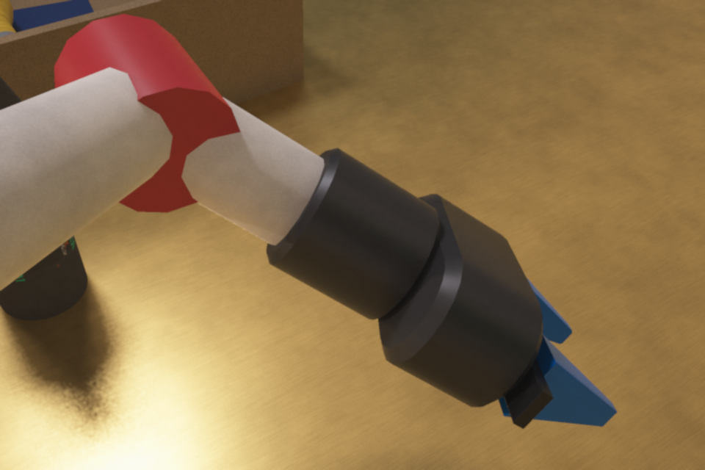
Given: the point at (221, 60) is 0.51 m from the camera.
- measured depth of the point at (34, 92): 0.437 m.
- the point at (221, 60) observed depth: 0.51 m.
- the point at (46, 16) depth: 0.617 m.
